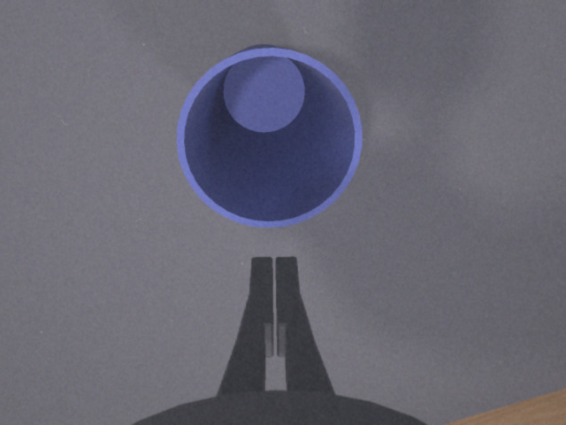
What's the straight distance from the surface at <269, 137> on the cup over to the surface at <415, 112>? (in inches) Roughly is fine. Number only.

4

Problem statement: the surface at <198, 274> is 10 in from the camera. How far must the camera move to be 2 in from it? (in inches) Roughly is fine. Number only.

8

